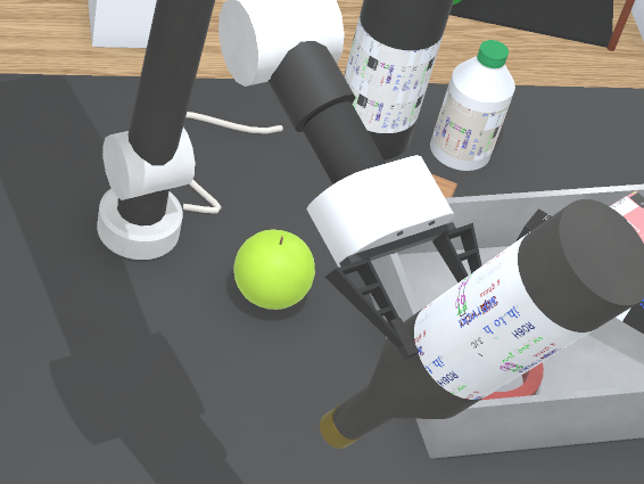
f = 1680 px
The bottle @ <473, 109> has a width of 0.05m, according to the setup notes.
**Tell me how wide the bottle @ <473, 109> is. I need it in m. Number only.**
0.05

